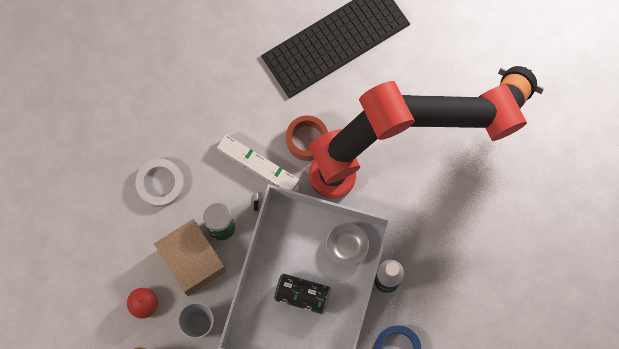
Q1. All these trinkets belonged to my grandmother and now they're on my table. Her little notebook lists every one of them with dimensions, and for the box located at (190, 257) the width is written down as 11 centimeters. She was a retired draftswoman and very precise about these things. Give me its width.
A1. 11 centimeters.

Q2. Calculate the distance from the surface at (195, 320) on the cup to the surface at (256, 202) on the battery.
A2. Approximately 32 centimeters.

